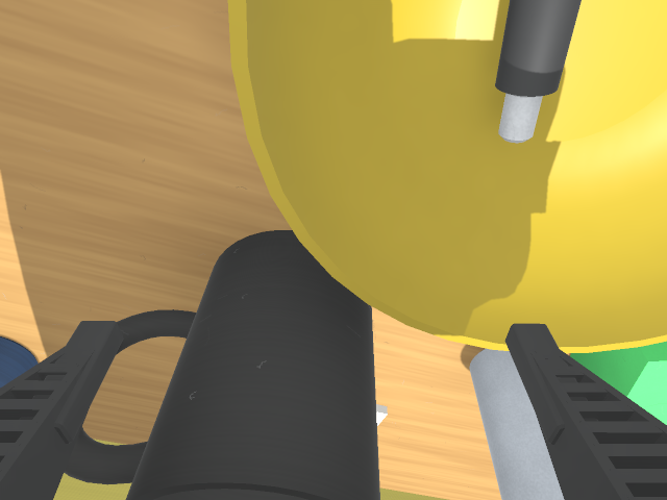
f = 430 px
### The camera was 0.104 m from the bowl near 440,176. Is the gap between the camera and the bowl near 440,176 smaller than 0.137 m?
Yes

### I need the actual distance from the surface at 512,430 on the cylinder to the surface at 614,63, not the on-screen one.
0.104 m

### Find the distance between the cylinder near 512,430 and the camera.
0.131 m

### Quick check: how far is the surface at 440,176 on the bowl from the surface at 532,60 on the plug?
0.032 m

